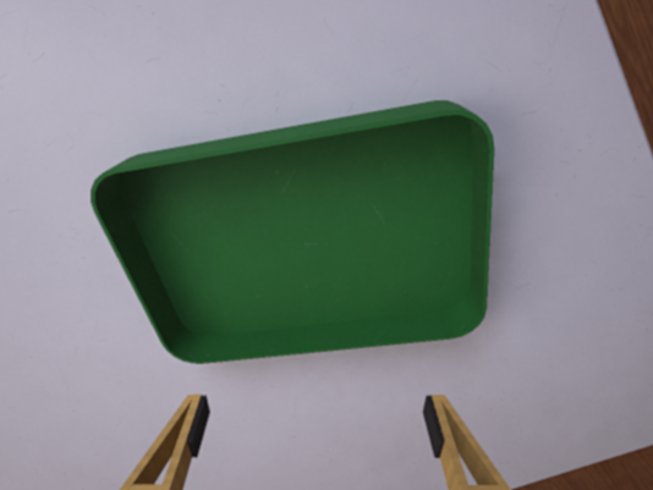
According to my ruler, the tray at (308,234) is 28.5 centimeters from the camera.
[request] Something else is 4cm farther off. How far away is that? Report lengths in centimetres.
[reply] 32.5
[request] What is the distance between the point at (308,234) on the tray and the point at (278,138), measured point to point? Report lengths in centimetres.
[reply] 8.2
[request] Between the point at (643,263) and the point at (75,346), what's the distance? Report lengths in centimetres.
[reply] 48.6
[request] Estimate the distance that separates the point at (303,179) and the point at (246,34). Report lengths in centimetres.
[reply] 9.2
